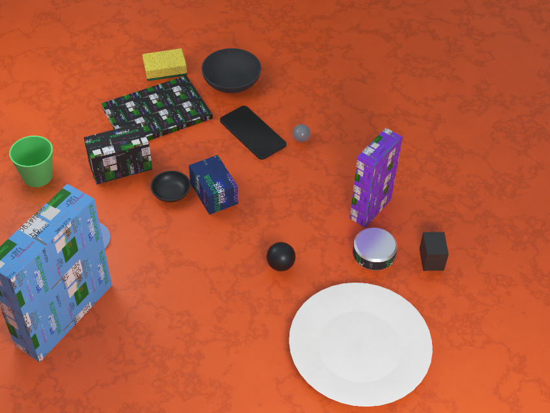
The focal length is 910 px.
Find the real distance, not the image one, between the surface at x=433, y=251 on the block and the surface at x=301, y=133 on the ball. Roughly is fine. 0.4 meters.
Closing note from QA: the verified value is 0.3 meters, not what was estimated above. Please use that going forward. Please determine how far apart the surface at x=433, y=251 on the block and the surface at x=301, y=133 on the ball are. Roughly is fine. 0.3 meters.
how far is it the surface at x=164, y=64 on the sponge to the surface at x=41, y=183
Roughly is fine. 0.3 meters.
